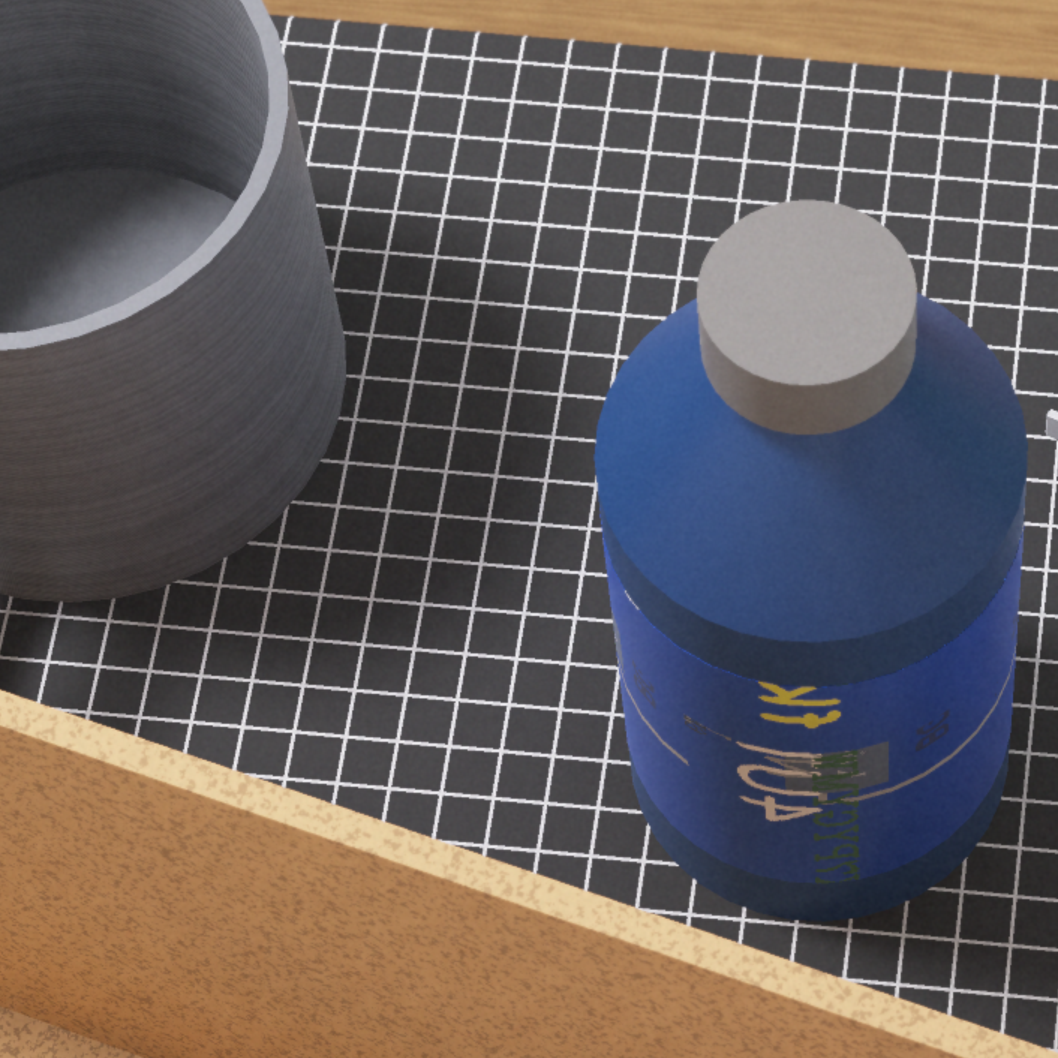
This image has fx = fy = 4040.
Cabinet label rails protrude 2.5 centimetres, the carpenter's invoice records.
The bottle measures 6.1 centimetres across.
